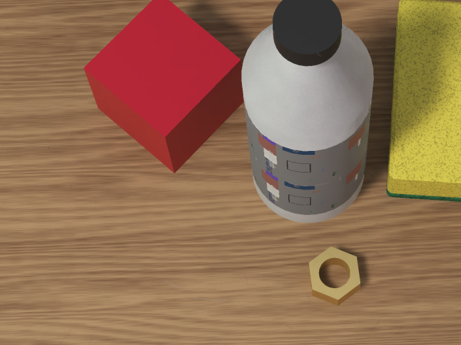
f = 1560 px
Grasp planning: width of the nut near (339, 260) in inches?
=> 1 in
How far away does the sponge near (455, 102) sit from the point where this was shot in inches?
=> 32.9 in
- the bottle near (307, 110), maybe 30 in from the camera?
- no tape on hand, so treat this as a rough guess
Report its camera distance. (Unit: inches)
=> 27.8 in
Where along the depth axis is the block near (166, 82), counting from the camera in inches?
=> 31.8 in
